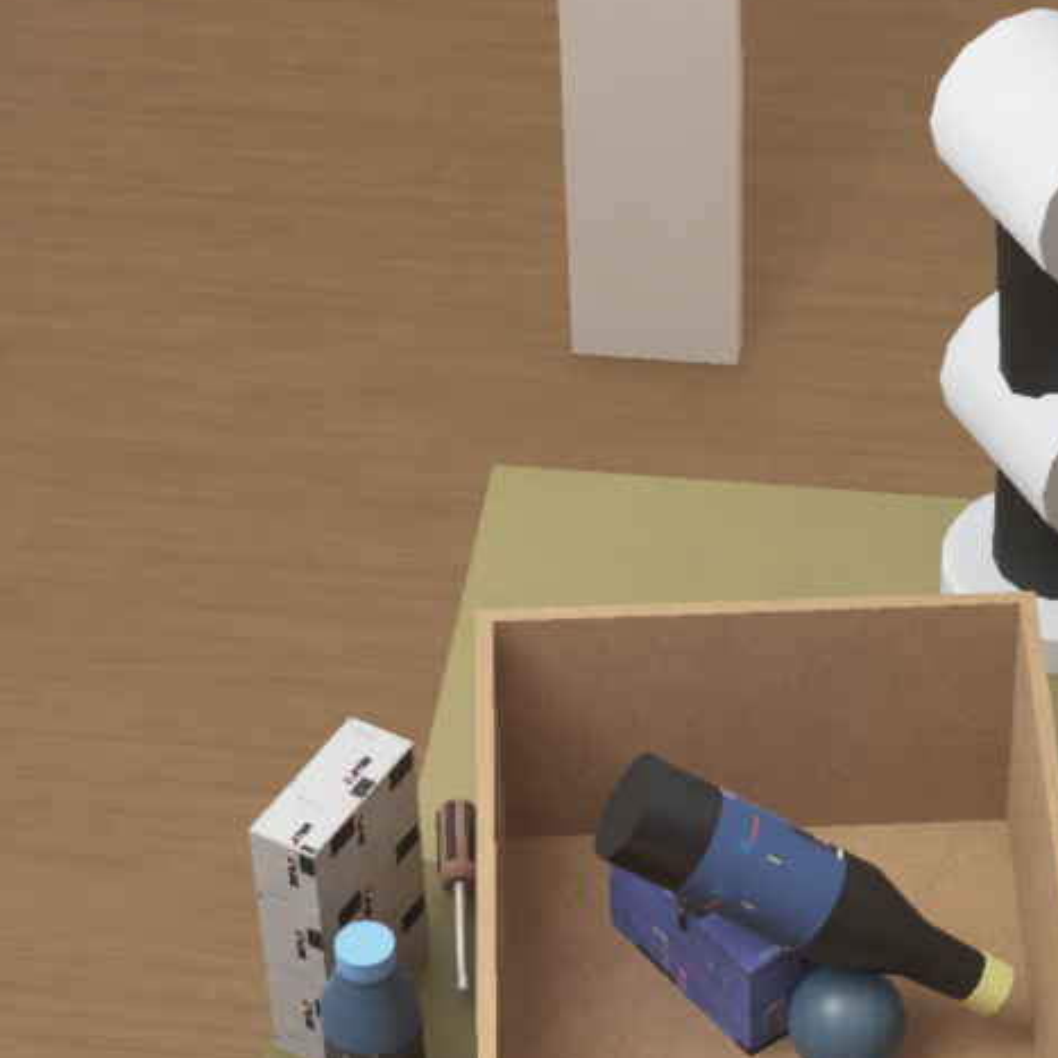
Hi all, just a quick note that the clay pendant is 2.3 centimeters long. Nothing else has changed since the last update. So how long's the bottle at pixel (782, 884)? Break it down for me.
Depth ≈ 216.9 cm
Edges: (609, 797), (1007, 996)
Size in pixels = sqrt((1007 - 609)^2 + (996 - 797)^2) = 445 px
Focal length ≈ 4190 px
Real size = depth * size in pixels / focal length = 216.9 * 445 / 4190 = 23.0 cm
